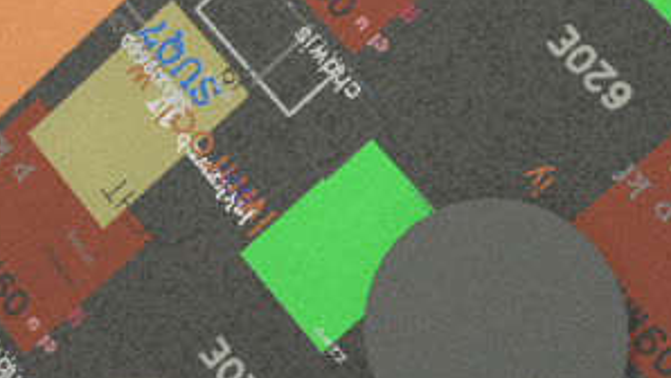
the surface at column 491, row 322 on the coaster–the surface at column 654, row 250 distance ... 6cm.
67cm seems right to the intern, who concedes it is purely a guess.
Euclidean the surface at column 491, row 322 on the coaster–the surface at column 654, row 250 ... 6cm.
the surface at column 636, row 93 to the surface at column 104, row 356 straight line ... 21cm.
